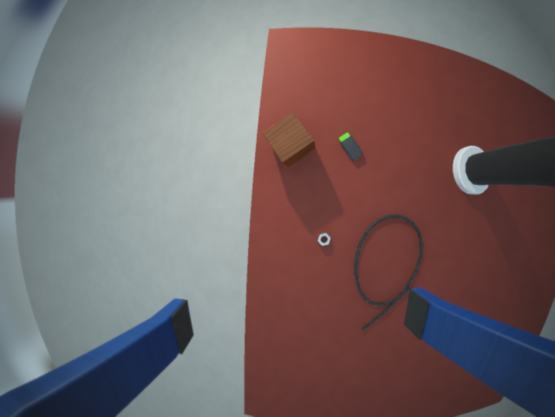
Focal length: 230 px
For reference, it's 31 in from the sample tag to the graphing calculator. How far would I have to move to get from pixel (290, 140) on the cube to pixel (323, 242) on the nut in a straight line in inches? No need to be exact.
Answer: 7 in
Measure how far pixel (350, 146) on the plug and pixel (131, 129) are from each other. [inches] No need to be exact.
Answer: 54 in
